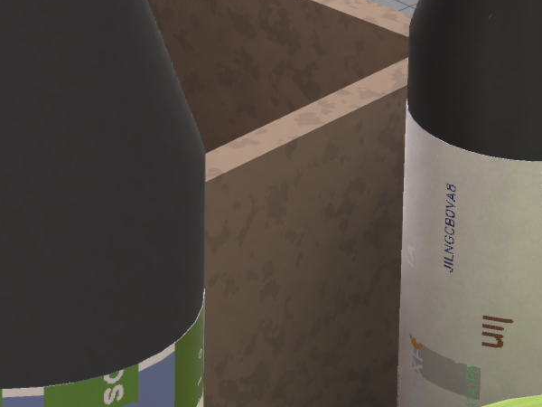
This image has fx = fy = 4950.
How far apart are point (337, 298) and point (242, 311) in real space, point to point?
27mm
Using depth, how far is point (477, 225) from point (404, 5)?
259mm
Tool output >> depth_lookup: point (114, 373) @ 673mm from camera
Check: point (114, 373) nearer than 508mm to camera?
no
